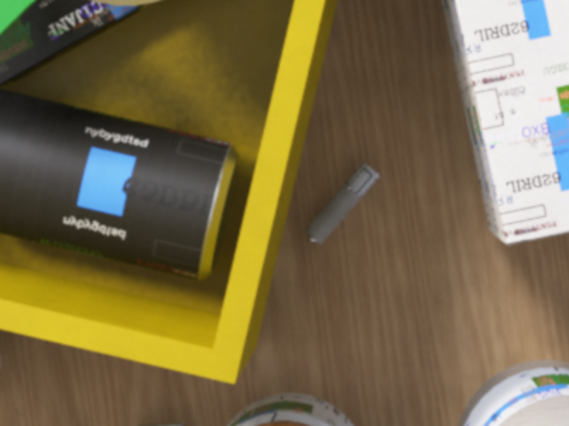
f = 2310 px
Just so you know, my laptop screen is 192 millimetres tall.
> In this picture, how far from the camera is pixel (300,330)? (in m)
roughly 1.122 metres
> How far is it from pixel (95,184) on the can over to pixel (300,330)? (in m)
roughly 0.135 metres
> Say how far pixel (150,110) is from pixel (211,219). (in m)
roughly 0.089 metres
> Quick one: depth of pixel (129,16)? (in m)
roughly 1.111 metres
